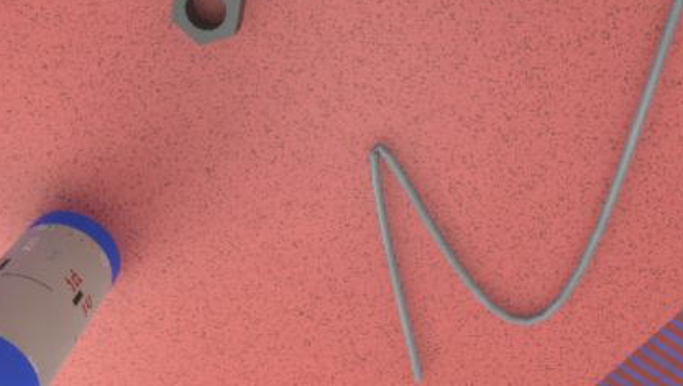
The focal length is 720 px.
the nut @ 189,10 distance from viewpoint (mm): 347
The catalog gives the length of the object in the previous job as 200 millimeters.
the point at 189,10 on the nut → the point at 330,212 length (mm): 135
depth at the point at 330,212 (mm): 405
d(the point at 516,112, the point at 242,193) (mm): 154
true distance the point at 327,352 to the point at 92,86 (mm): 211
